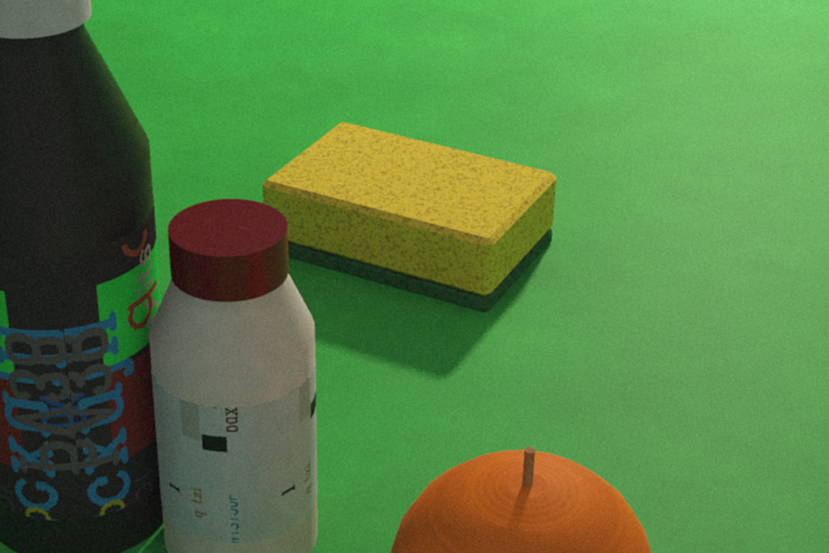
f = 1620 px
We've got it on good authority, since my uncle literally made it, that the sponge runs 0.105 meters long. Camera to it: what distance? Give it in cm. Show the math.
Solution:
True span = 10.5 cm (from the question)
Edges: (265, 181), (544, 248)
Apparent span = √((544 - 265)² + (248 - 181)²) = 287 px
Depth = focal length × true span / apparent span = 1620 × 10.5 / 287 = 59.3 cm
